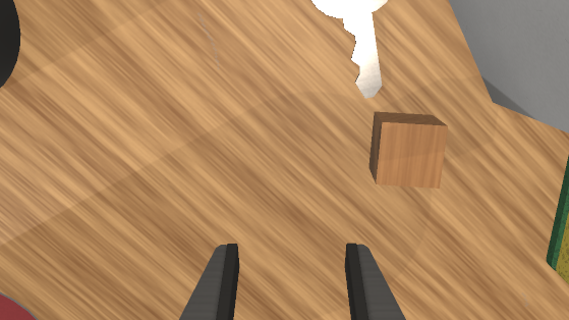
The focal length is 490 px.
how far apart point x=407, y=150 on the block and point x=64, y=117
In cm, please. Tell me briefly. I get 11 centimetres.
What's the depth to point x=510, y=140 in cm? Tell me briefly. Estimated at 16 centimetres.
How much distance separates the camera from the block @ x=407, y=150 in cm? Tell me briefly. I'd say 14 centimetres.
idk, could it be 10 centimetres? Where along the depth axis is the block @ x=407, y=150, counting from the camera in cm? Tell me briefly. Approximately 14 centimetres.
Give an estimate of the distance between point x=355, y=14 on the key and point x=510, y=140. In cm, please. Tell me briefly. Around 6 centimetres, point to point.
